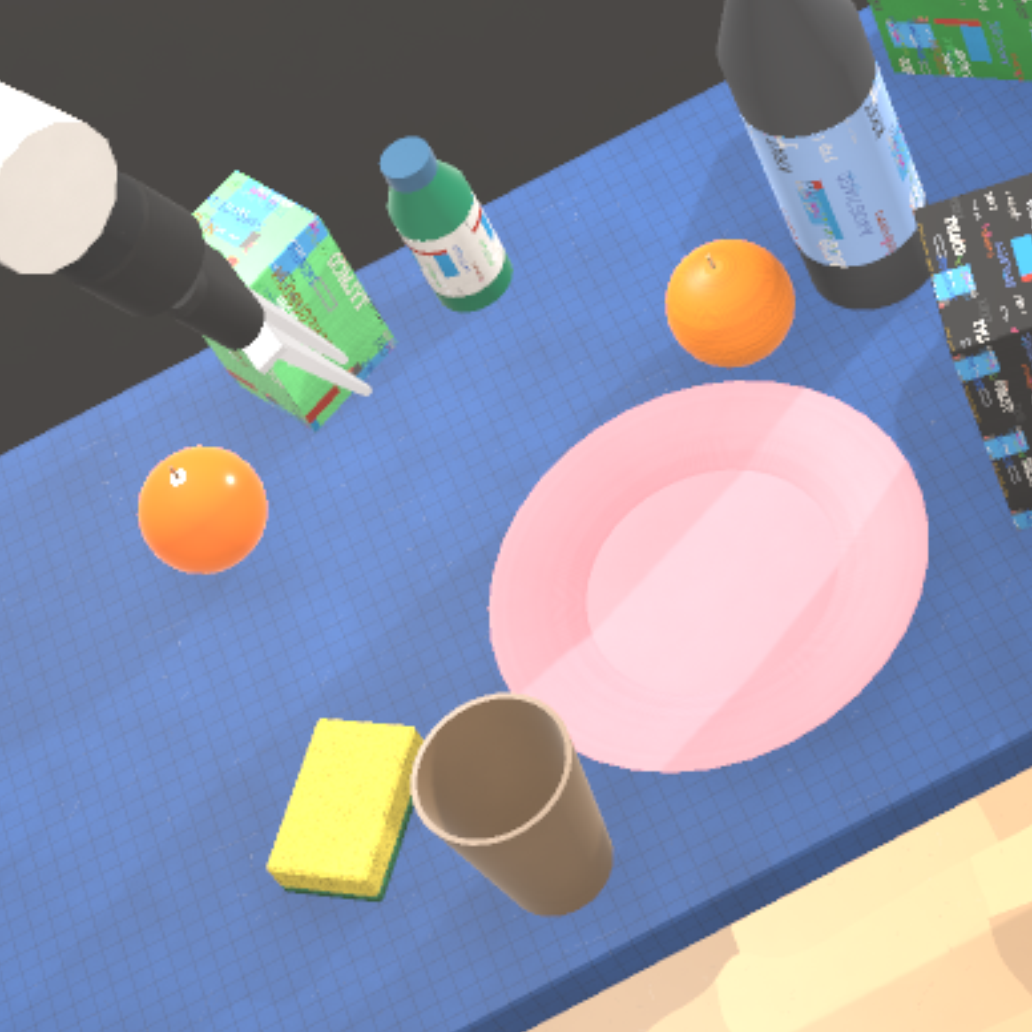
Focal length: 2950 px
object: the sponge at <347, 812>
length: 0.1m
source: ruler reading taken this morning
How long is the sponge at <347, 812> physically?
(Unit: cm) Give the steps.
Physical size = 10.0 cm, as given
Answer: 10.0 cm
